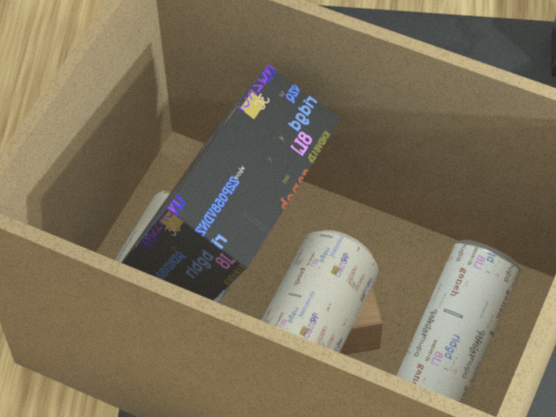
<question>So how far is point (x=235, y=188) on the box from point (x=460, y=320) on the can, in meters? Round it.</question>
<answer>about 0.19 m</answer>
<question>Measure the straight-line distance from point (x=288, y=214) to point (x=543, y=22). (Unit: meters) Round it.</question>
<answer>about 0.32 m</answer>
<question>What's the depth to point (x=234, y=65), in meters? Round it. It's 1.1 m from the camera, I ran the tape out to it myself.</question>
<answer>1.1 m</answer>
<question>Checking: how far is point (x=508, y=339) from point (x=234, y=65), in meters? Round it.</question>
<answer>about 0.3 m</answer>
